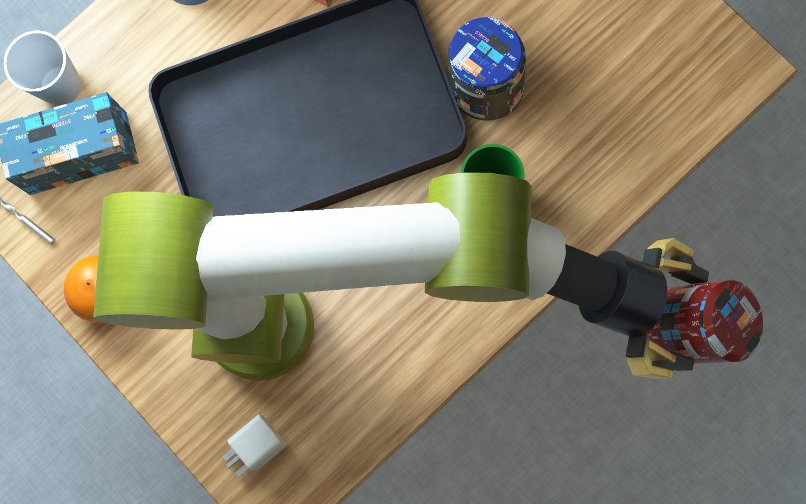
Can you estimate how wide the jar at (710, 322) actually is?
Roughly 10 cm.
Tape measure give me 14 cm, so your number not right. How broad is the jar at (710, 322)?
The answer is 14 cm.
